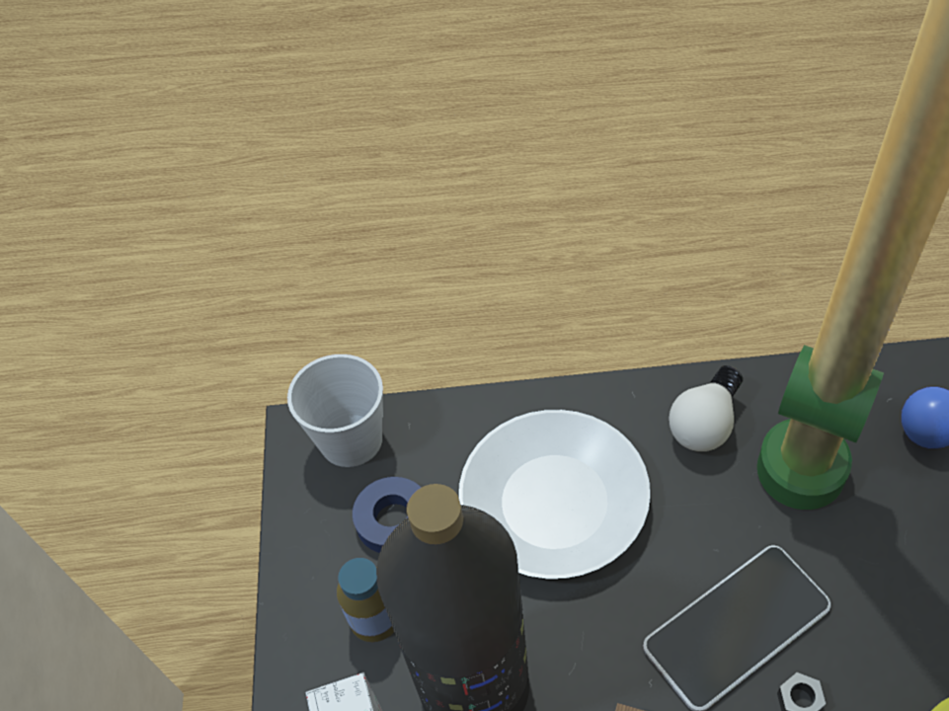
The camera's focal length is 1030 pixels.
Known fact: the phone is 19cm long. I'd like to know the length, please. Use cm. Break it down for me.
Physical size = 19.0 cm (as stated)
Answer: 19.0 cm
